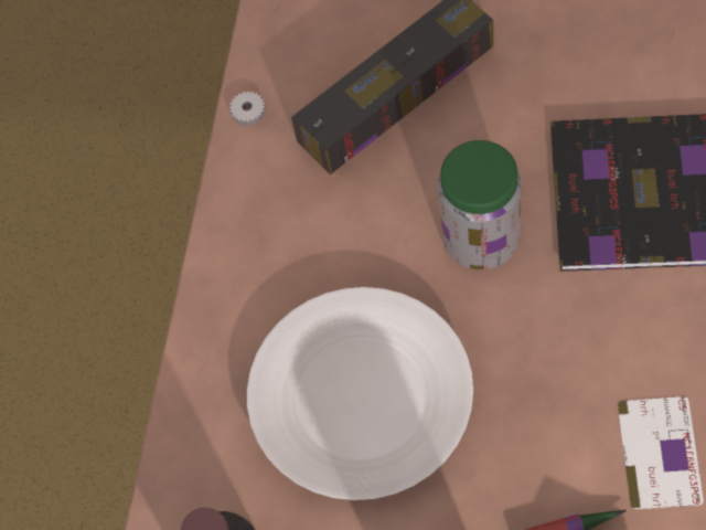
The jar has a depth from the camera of 114.8 cm.
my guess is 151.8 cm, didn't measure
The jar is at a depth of 114.8 cm.
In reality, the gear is 3 cm wide.
